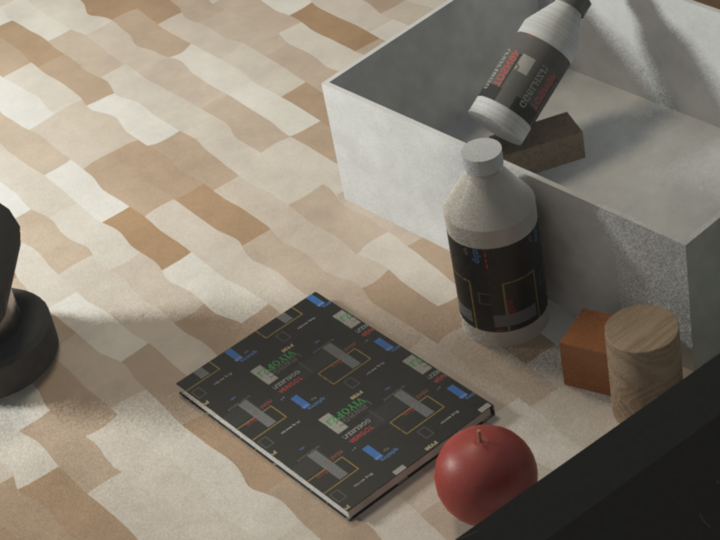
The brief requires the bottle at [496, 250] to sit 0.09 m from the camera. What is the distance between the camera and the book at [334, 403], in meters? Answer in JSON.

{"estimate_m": 1.44}

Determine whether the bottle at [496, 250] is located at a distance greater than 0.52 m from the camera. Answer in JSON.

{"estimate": true}

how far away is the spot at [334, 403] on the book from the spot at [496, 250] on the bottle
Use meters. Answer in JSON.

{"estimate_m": 0.17}

